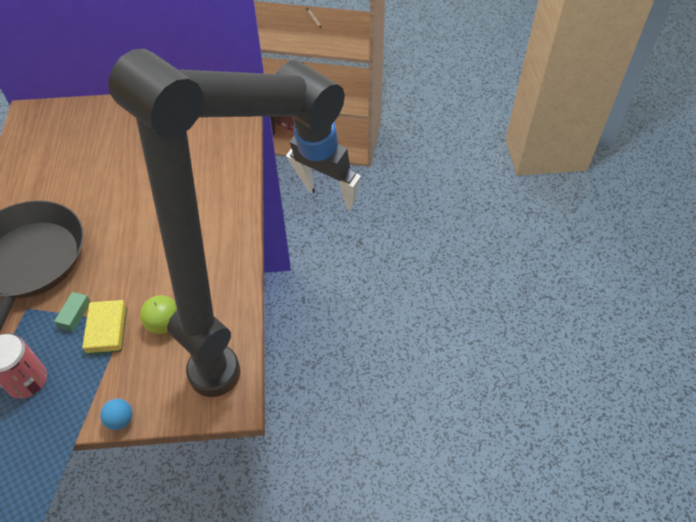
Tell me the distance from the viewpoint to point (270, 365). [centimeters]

That's 214 centimeters.

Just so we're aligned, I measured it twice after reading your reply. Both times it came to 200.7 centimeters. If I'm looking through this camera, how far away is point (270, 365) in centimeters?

That's 200.7 centimeters.

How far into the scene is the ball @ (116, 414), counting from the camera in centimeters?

Depth: 106.2 centimeters.

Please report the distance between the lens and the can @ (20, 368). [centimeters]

106.7 centimeters.

